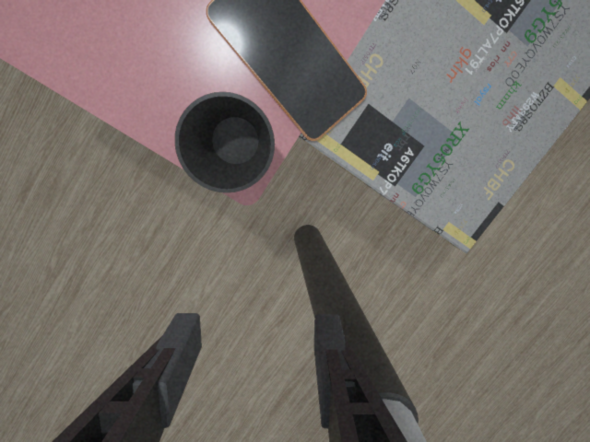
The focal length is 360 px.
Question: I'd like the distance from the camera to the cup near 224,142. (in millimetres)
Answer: The depth is 350 mm.

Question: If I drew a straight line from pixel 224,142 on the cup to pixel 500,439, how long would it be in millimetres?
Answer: I get 1722 mm.

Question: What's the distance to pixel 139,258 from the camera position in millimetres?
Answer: Looks like 1162 mm.

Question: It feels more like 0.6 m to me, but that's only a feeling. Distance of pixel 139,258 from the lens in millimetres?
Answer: It's roughly 1162 mm from the lens.

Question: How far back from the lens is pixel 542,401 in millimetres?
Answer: That's 1429 mm.

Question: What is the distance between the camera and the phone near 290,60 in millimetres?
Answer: It's about 333 mm away.

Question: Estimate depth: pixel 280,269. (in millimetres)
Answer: Its depth is about 1209 mm.

